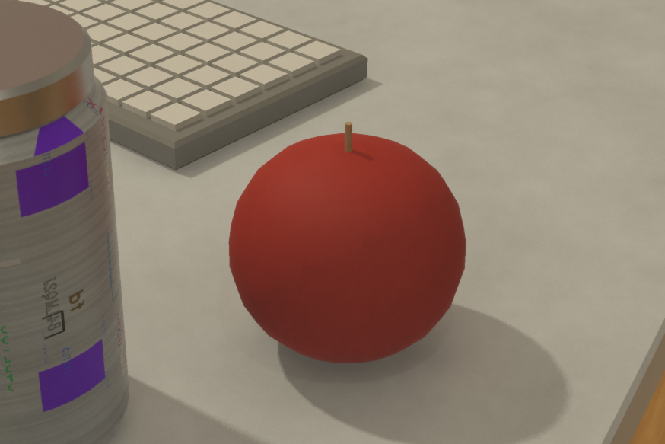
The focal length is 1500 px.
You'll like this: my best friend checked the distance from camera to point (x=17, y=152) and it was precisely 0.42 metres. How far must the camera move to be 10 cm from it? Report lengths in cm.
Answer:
That would be 32 cm.
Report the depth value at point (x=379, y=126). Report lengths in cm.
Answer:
That's 69.7 cm.
